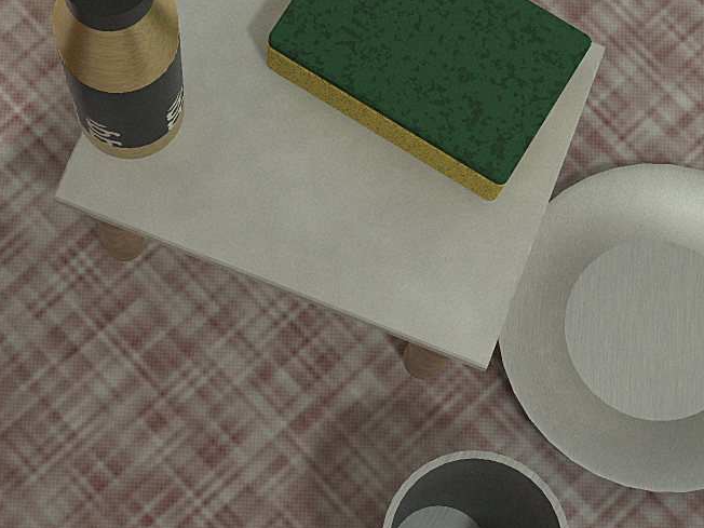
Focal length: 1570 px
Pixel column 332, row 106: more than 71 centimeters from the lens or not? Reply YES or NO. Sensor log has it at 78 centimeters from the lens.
YES.
